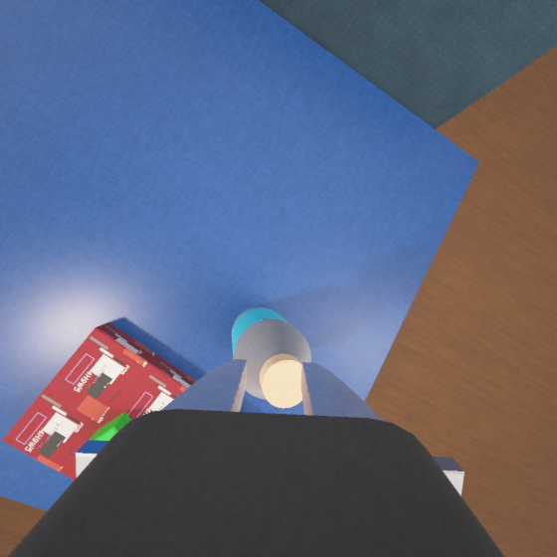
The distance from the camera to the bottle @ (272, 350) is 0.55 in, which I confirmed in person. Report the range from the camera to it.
0.55 in can't be right. It looks like about 7.4 in.
